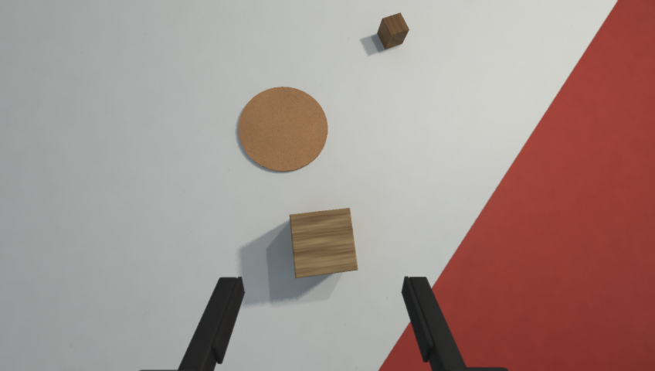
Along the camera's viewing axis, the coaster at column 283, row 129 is 12.1 inches out.
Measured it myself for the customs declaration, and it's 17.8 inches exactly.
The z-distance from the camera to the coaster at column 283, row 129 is 17.8 inches.
